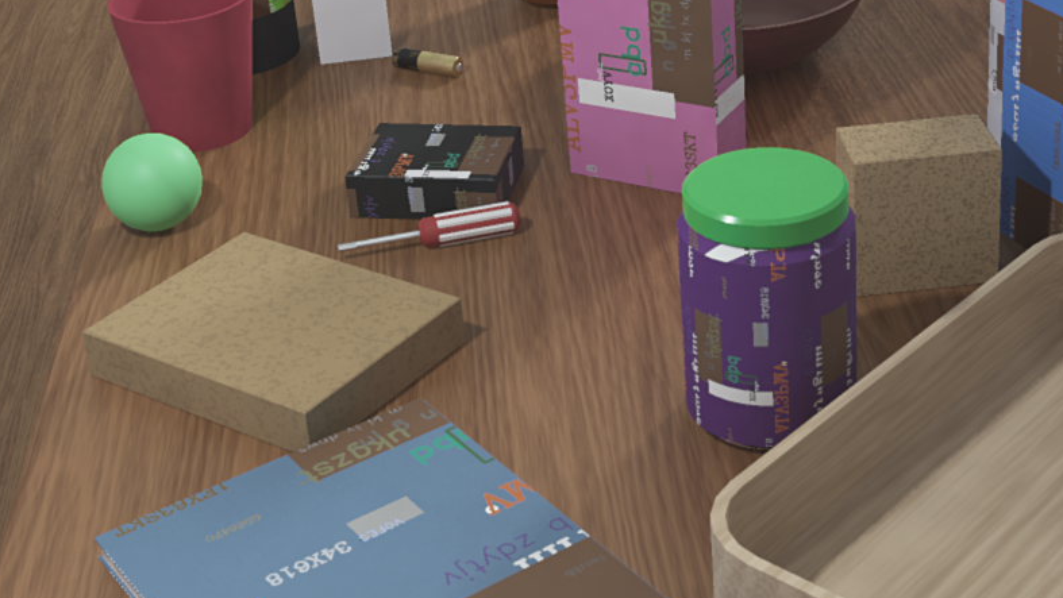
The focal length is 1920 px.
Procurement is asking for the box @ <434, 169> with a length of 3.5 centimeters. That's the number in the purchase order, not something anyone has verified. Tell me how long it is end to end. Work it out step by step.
Depth ≈ 112.4 cm
Endpoints: (349, 170), (520, 173)
Size in the image = sqrt((520 - 349)^2 + (173 - 170)^2) = 171 px
Physical size = depth * size in the image / focal length = 112.4 * 171 / 1920 = 10.0 cm
